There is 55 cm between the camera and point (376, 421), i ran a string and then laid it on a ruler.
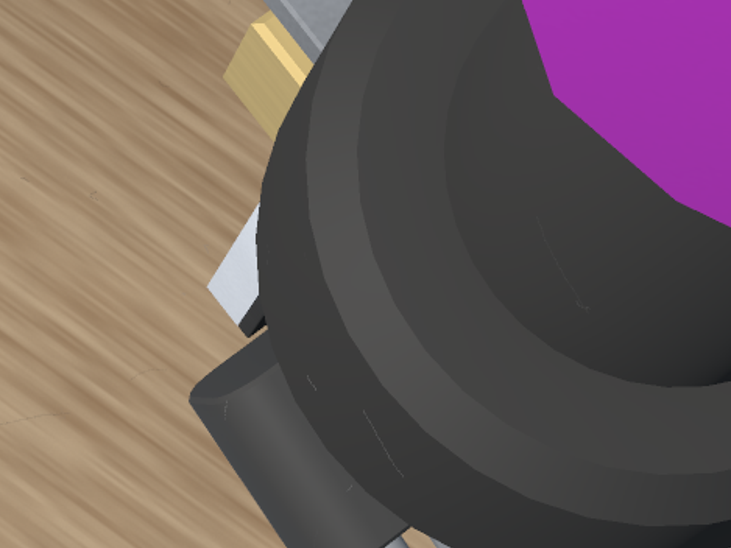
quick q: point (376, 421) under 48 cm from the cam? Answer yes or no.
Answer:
No.
